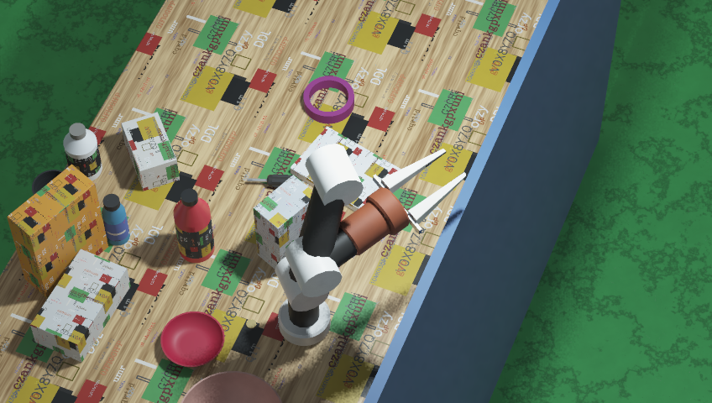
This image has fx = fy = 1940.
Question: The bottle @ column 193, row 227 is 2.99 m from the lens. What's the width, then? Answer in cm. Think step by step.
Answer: Distance from the camera = 299.0 cm (given)
Edges: (175, 228), (211, 223)
Apparent size = √((211 − 175)² + (228 − 223)²) = 36 px
Real size = distance from the camera × apparent size / focal length = 299.0 × 36 / 1940 = 5.5 cm
